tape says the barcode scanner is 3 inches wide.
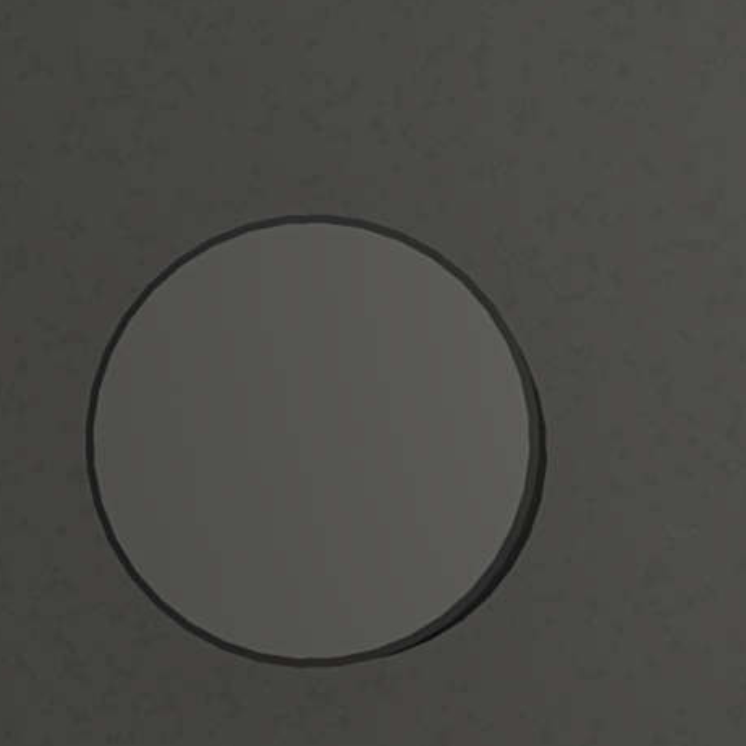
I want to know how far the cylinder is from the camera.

13 inches

